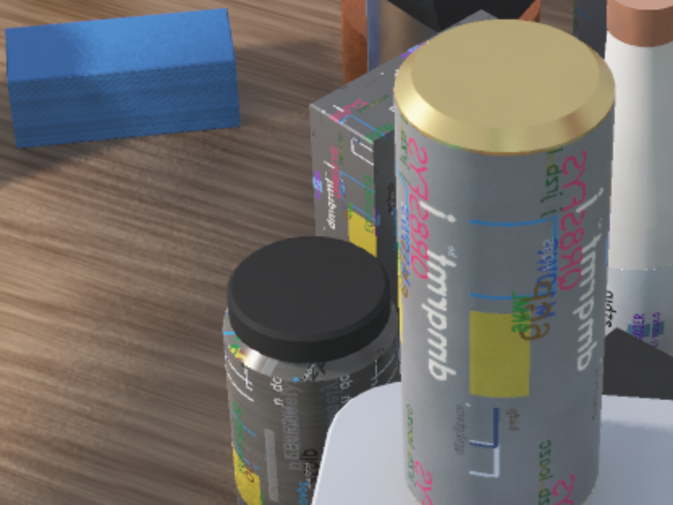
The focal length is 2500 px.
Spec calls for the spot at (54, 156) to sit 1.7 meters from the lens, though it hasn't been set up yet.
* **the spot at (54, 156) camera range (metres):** 1.27
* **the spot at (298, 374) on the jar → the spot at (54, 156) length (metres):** 0.35
